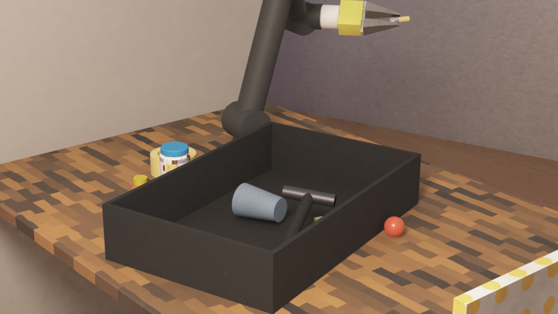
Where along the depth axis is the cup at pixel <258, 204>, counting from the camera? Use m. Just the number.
2.15
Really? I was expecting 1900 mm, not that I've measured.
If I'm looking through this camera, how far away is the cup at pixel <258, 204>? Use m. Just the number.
2.15
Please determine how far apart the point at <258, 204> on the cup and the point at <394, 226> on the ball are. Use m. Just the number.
0.29
